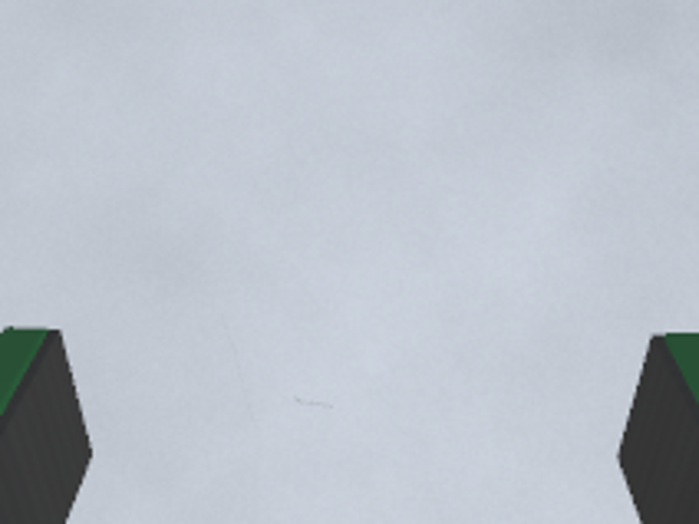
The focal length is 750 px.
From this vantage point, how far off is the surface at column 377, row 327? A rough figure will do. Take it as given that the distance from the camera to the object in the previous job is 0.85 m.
0.13 m, roughly.

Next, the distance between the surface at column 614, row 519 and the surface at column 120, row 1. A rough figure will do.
roughly 0.12 m

